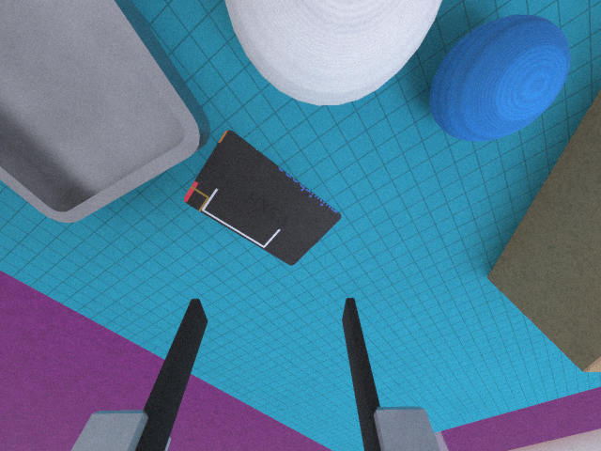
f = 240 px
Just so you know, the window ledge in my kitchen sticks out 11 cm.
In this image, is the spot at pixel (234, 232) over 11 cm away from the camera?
Yes.
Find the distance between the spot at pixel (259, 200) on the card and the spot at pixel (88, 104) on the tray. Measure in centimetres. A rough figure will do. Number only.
9
